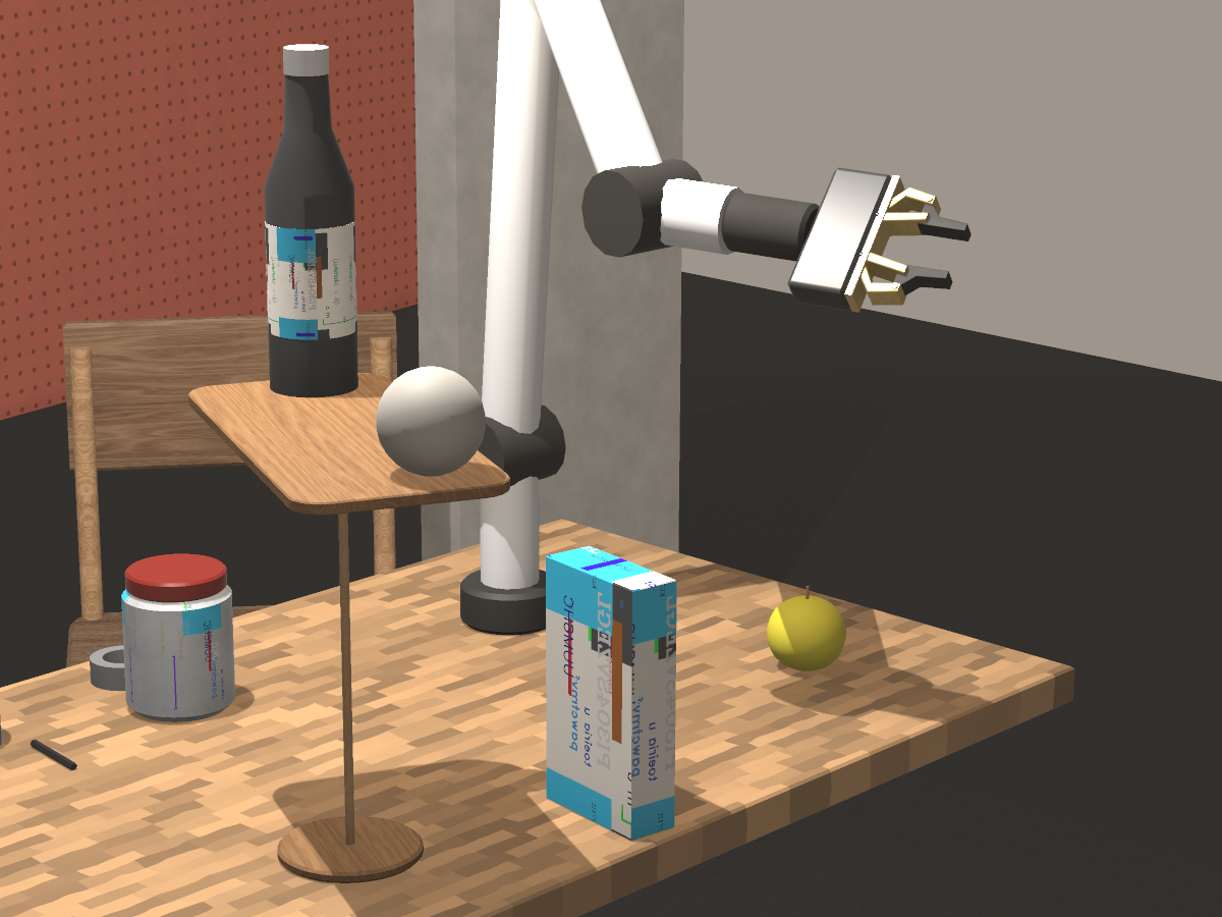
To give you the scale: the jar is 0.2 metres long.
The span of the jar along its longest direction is 0.2 metres.
